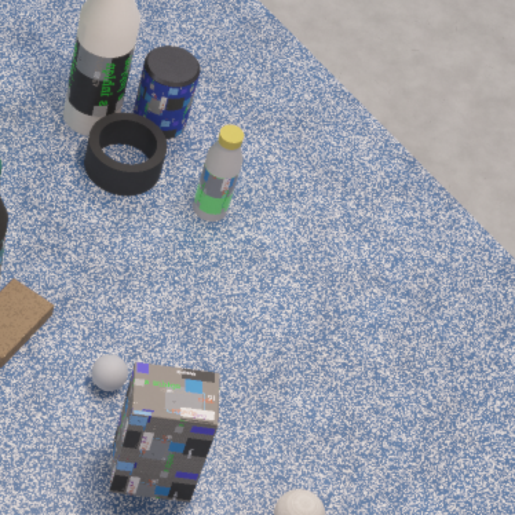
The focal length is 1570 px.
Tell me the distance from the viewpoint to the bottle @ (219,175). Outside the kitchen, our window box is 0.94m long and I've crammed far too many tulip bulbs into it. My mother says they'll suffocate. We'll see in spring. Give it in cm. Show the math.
Real size ~ 4.4 cm
Edges: (202, 167), (237, 178)
Apparent size = sqrt((237 - 202)**2 + (178 - 167)**2) = 37 px
Distance from the camera = focal length * real size / apparent size = 1570 * 4.4 / 37 = 186.7 cm
